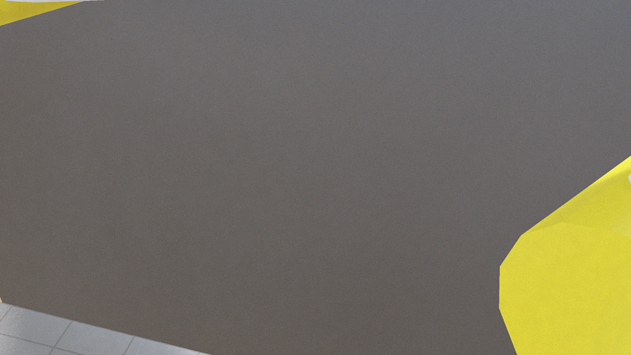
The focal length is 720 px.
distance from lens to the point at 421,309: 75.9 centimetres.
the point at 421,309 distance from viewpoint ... 75.9 centimetres.
